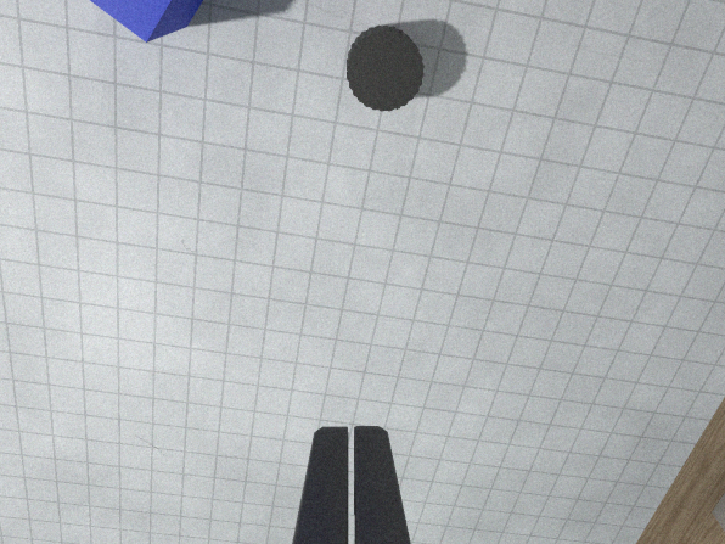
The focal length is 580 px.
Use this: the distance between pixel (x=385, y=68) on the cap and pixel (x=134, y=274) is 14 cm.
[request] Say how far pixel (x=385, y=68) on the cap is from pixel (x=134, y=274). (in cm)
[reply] 14 cm.
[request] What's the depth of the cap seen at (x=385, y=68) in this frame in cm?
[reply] ~19.3 cm.
